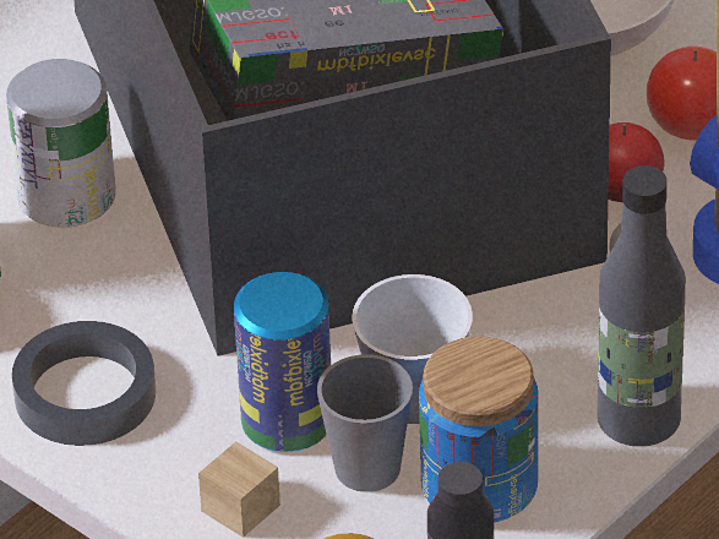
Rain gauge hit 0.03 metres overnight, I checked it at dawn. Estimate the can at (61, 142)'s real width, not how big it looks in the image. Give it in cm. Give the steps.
Depth ~ 329.2 cm
Endpoints: (13, 147), (111, 138)
Apparent size = sqrt((111 - 13)**2 + (147 - 138)**2) = 98 px
Focal length ~ 4470 px
Actual size = depth * apparent size / focal length = 329.2 * 98 / 4470 = 7.2 cm
